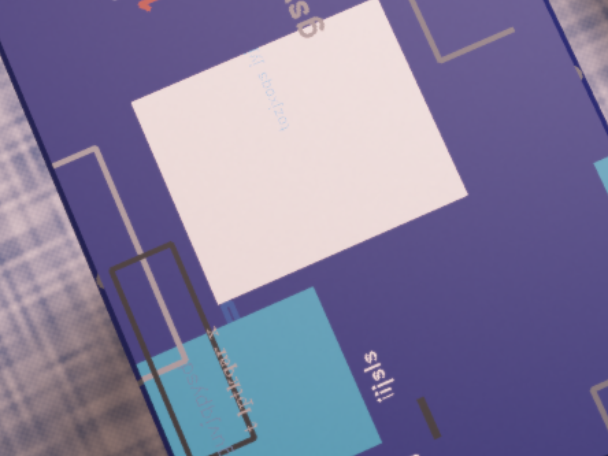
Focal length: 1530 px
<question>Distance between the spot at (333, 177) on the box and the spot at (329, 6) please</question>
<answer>~2.1 cm</answer>
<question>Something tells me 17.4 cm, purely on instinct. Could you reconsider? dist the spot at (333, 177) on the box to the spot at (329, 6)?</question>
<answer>roughly 2.1 cm</answer>
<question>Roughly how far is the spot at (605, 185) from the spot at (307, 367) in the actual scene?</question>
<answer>Around 4.1 cm.</answer>
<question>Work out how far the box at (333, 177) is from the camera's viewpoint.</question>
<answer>Maybe 18.1 cm.</answer>
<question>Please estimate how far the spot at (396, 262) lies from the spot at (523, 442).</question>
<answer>roughly 2.6 cm</answer>
